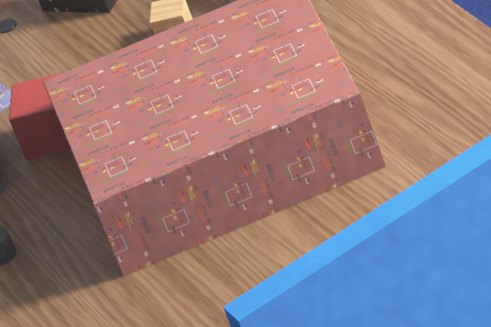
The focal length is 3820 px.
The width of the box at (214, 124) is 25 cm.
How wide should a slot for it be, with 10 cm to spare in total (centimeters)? 35
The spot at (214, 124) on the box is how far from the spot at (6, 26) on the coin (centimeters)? 43
